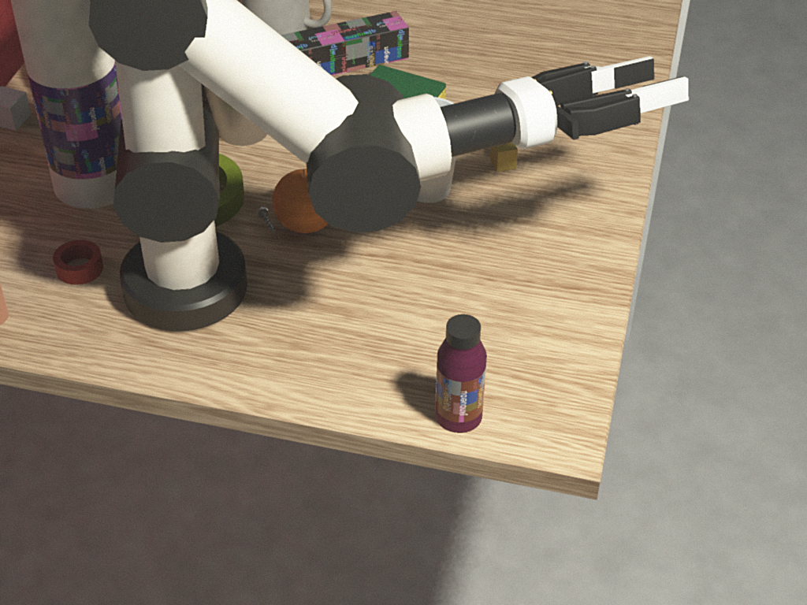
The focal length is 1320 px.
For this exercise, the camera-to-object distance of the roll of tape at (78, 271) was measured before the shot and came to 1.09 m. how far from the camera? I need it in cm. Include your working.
Distance = 109.0 cm (given)
Answer: 109.0 cm
